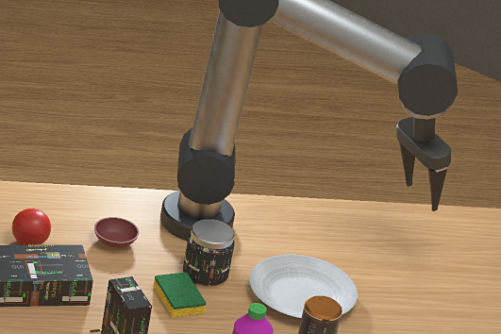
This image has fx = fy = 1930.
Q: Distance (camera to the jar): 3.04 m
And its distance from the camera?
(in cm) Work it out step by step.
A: Depth = 304.0 cm (from the question)
Answer: 304.0 cm
